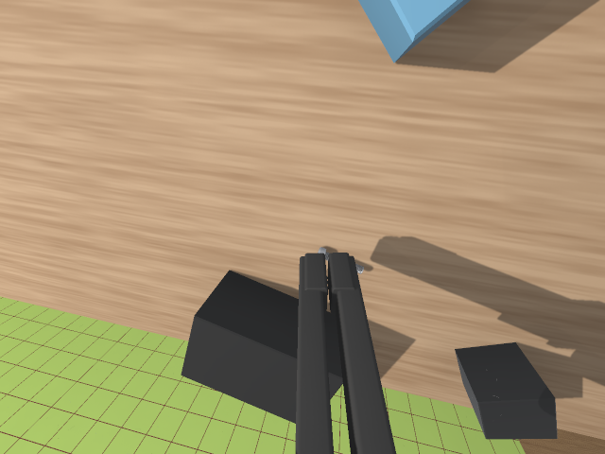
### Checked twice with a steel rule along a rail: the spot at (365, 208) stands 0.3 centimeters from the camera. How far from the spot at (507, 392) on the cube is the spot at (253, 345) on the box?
16.4 centimeters

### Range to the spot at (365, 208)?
Roughly 16 centimeters. The 0.3 centimeters figure must have the wrong number or unit.

